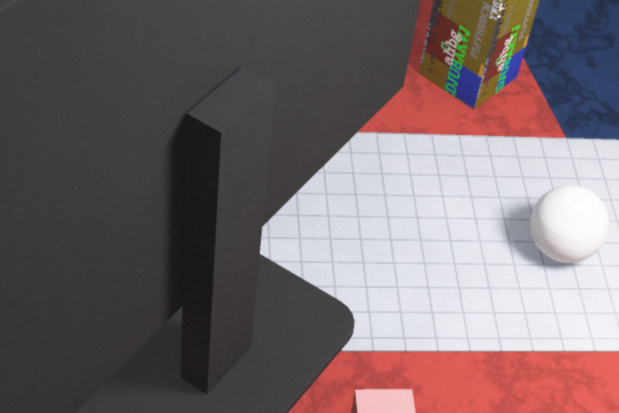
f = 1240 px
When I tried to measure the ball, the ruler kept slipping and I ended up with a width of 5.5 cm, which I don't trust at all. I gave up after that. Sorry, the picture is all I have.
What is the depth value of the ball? 101.9 cm
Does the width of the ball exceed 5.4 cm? yes
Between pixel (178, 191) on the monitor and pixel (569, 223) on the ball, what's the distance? 37.8 cm
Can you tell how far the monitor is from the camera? 77 cm
